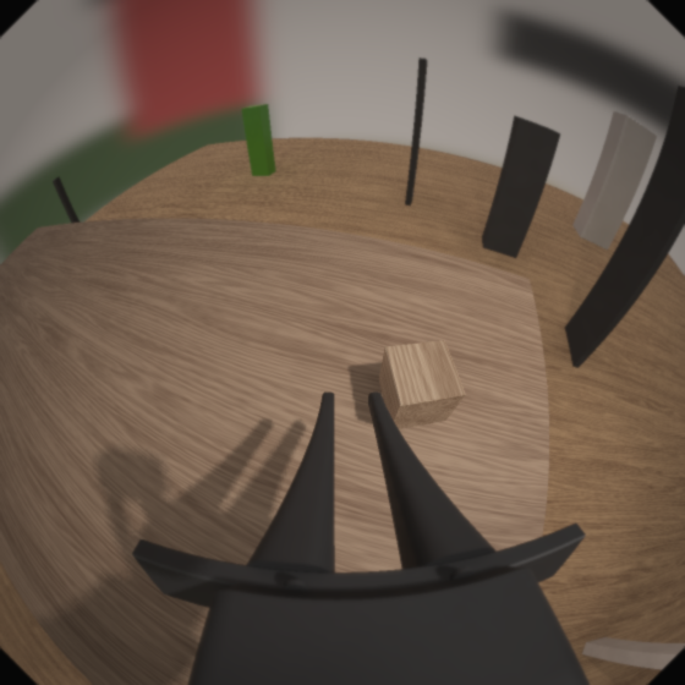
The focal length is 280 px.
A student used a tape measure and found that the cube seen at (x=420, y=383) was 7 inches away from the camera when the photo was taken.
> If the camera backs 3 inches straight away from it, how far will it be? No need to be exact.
10 inches.
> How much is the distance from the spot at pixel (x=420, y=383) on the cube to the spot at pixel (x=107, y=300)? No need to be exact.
Roughly 16 inches.
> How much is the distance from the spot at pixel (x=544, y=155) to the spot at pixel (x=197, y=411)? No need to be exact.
Roughly 67 inches.
